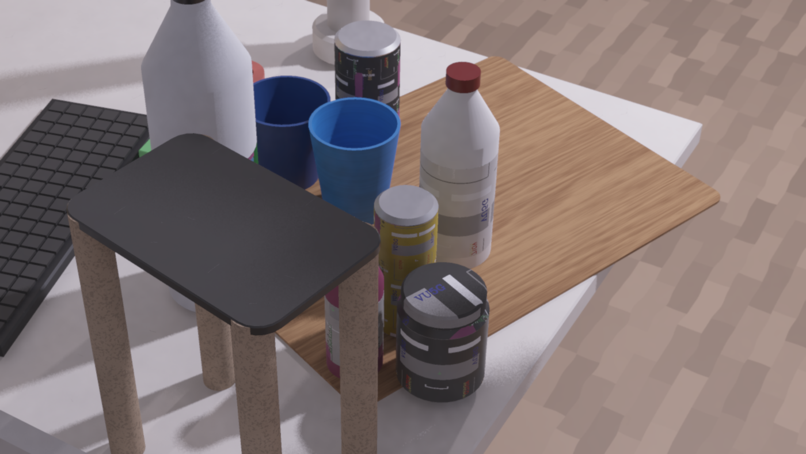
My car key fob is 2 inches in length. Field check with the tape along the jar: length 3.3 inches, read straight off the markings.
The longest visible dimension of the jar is 3.3 inches.
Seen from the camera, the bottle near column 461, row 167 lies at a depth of 33.3 inches.
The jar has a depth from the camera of 30.2 inches.
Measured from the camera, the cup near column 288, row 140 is 36.4 inches away.
